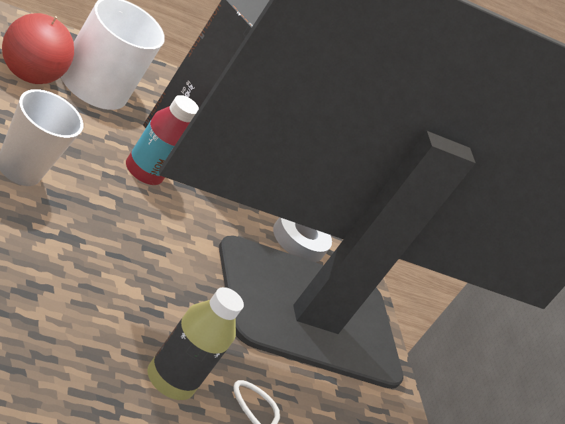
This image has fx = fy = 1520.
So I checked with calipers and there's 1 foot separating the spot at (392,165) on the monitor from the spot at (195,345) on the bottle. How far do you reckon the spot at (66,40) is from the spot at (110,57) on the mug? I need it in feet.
0.2 feet
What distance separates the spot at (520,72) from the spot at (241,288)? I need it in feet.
1.3 feet
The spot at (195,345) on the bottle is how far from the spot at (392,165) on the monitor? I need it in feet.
1 foot
